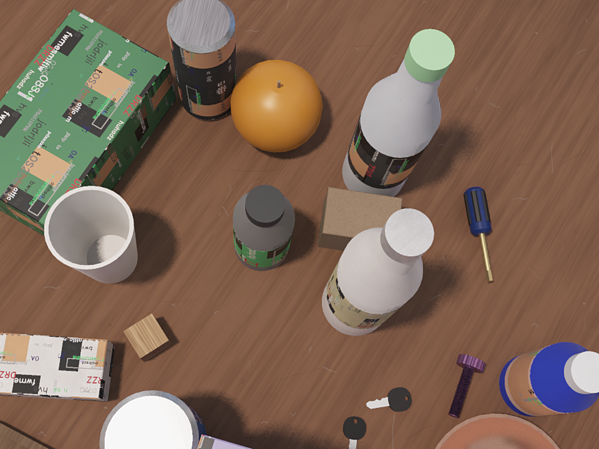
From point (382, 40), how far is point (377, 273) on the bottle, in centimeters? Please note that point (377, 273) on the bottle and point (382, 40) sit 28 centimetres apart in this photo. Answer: 28 centimetres
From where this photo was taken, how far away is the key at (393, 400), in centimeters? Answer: 54.4 centimetres
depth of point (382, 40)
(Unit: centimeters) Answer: 63.1 centimetres
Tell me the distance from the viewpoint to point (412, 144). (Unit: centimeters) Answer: 47.7 centimetres
